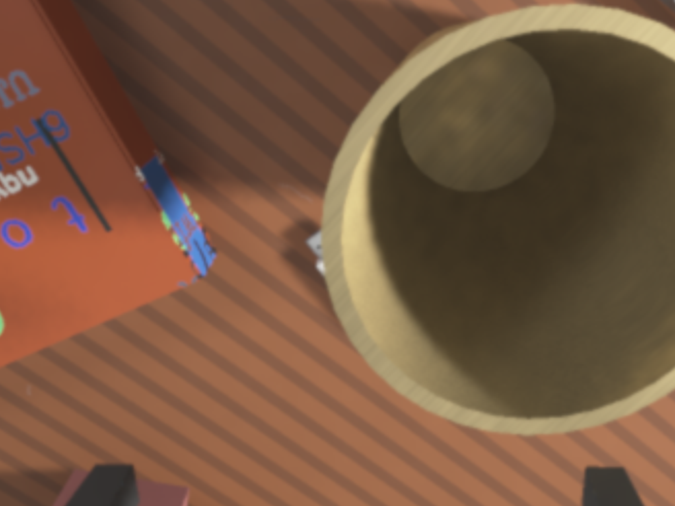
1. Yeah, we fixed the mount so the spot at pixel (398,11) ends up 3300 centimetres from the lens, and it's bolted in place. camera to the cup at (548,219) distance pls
17.4 centimetres.
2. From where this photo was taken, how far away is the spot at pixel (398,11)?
That 3300 centimetres doesn't fit this picture. I'd estimate 19.1 centimetres.
